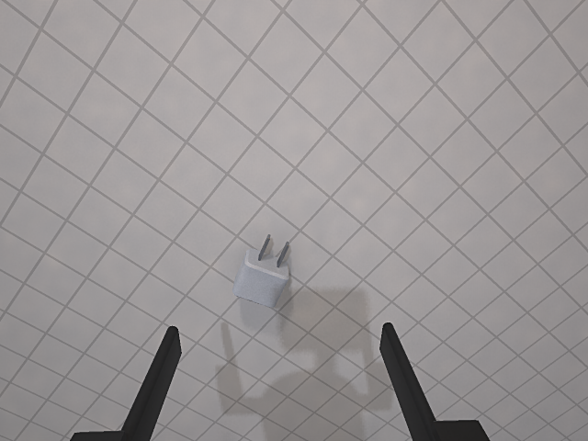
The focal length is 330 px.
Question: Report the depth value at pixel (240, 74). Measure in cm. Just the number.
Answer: 18.3

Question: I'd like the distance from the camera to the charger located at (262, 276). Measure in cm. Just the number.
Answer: 20.2

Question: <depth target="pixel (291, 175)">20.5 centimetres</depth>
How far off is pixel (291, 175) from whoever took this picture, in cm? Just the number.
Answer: 20.5

